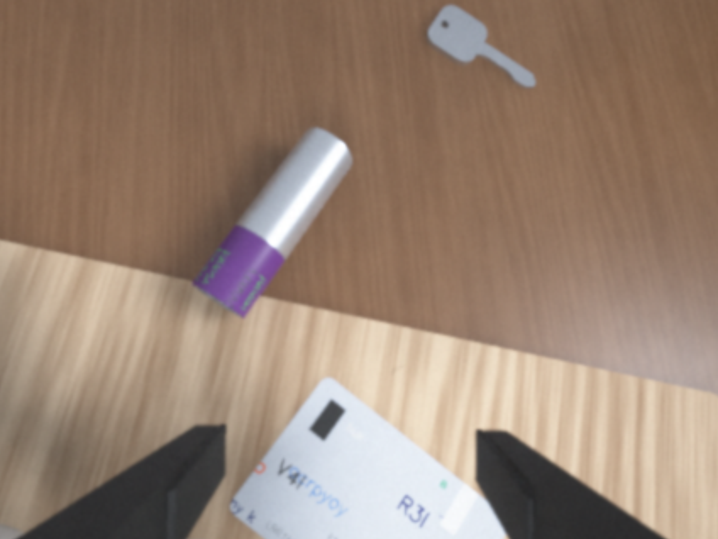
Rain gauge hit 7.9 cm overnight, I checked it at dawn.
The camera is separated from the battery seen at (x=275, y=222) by 14.9 cm.
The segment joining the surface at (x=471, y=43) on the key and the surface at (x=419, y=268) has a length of 10.7 cm.
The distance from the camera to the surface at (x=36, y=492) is 13.8 cm.
